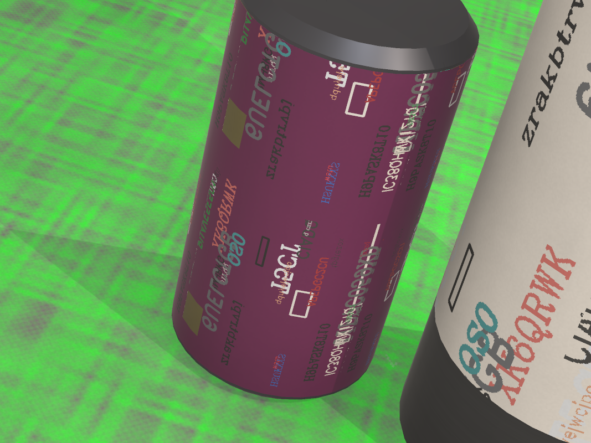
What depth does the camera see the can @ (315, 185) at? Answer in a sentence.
The can @ (315, 185) sits 32.6 centimeters from the camera.

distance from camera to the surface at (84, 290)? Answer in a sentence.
The surface at (84, 290) has a depth from the camera of 39.7 centimeters.

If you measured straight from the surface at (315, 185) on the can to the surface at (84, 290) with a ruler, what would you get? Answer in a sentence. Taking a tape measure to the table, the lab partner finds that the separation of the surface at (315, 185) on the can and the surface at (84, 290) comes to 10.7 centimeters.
Between the surface at (315, 185) on the can and the surface at (84, 290), the distance is 10.7 centimeters.

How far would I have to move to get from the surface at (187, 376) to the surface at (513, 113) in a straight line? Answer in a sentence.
The Euclidean distance from the surface at (187, 376) to the surface at (513, 113) measures 13 centimeters.

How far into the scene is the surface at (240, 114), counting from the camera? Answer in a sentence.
The range from the camera to the surface at (240, 114) is 33 centimeters.

